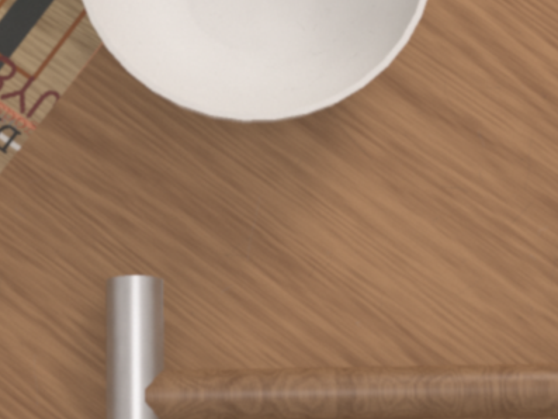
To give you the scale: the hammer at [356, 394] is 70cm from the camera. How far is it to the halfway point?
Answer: 35cm.
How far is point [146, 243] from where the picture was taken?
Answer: 74.2cm.
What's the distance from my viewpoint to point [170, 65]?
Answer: 74.5cm.
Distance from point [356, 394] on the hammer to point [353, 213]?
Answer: 11.1cm.
